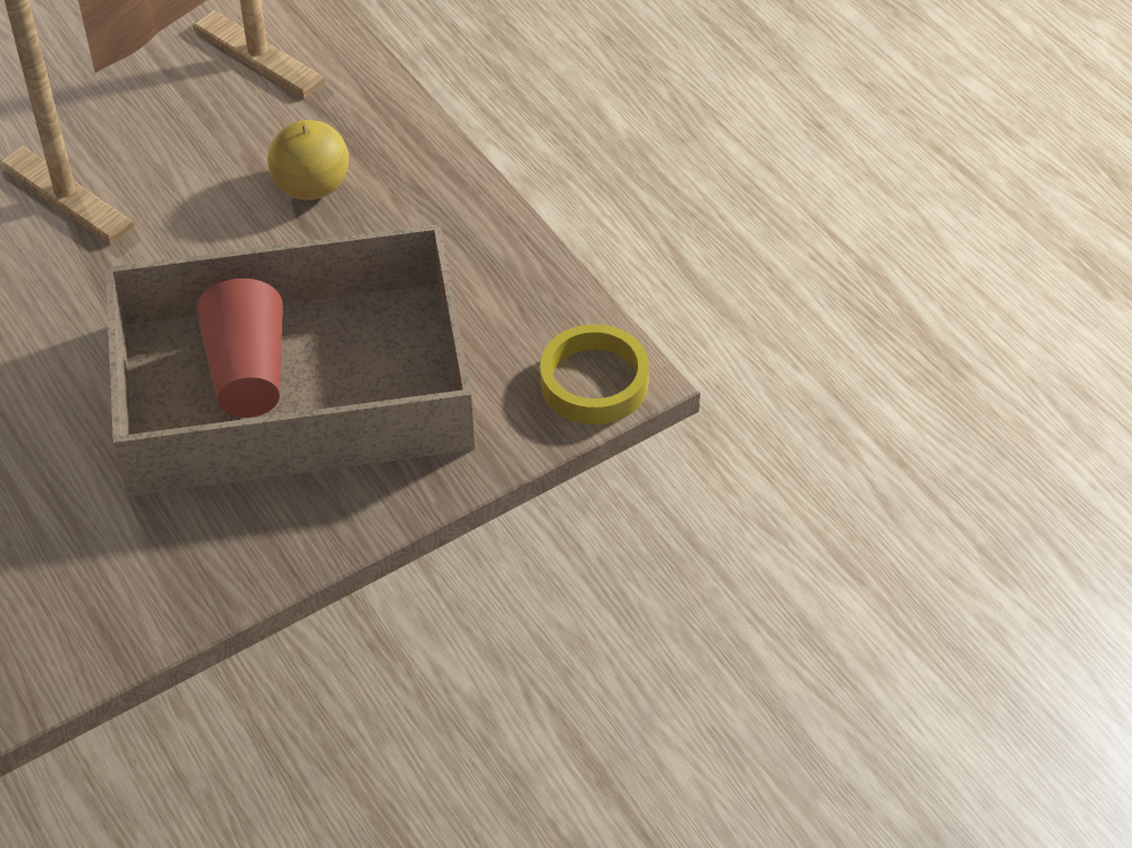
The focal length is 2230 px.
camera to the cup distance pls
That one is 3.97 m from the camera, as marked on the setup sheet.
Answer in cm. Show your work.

Depth = 397.0 cm, as given
Answer: 397.0 cm
